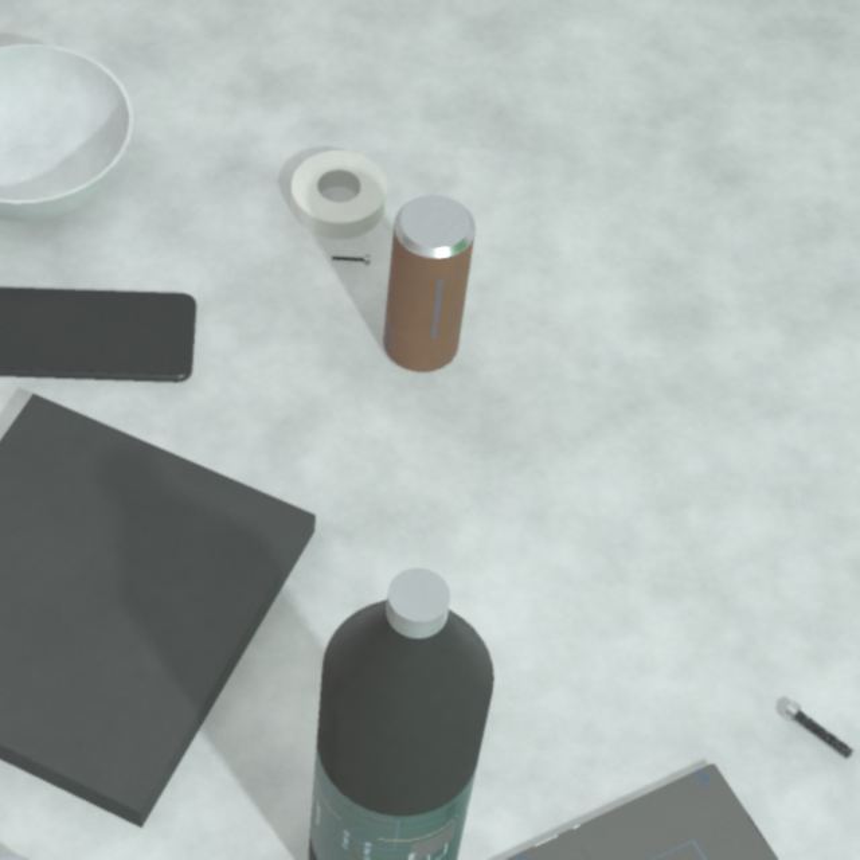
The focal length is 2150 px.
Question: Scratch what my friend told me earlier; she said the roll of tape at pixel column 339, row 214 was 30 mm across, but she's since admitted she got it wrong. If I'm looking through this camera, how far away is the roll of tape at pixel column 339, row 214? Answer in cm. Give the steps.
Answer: True size ≈ 6.8 cm
Edge pixels: (292, 194), (386, 194)
Size in the image = 386 - 292 = 94 px
Distance = focal length · true size / size in the image = 2150 · 6.8 / 94 = 155.5 cm
